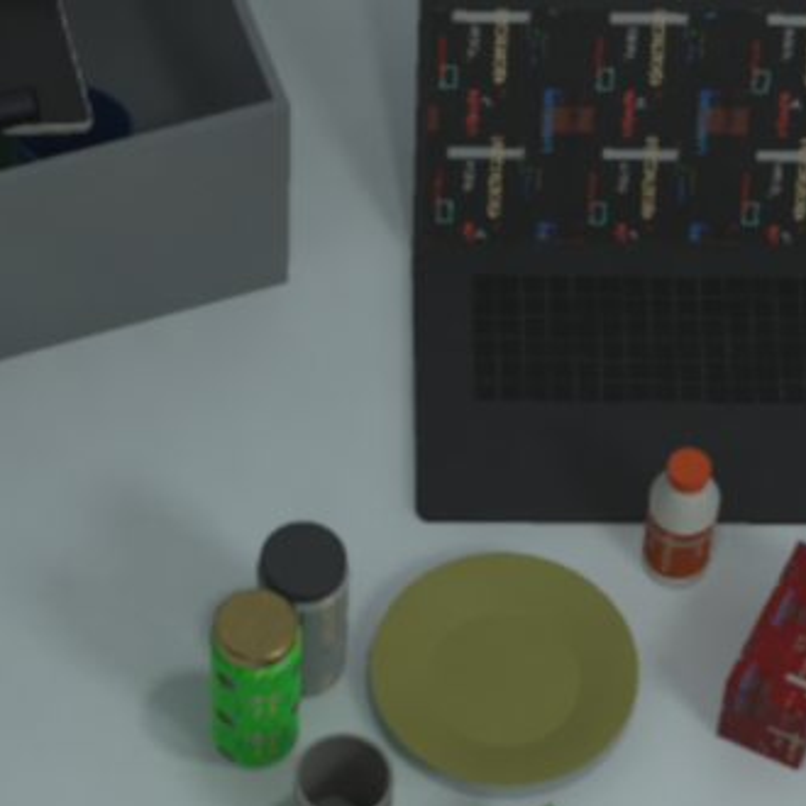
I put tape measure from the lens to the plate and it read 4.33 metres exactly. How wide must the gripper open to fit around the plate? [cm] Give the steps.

Depth = 433.0 cm (from the question)
Opposite edges: (372, 669), (638, 669)
Apparent span = 638 - 372 = 266 px
Focal length ~ 4630 px
Actual span = depth * apparent span / focal length = 433.0 * 266 / 4630 = 24.9 cm
